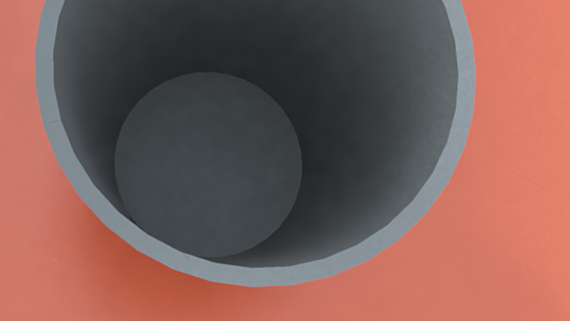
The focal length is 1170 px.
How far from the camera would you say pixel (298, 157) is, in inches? 11.3in.
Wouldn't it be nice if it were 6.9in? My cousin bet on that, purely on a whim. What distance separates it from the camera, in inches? 11.3in.
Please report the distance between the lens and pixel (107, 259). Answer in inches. 11in.
